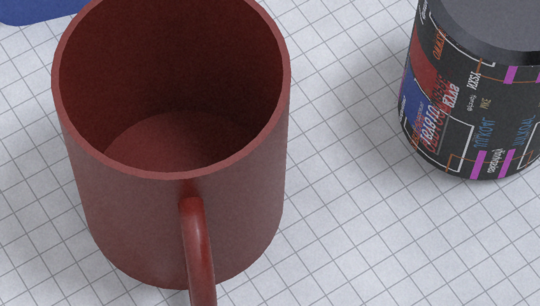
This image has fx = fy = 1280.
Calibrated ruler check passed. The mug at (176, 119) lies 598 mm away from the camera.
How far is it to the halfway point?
That comes to 299 mm.

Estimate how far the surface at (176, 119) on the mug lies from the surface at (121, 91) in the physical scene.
It comes to 42 mm.

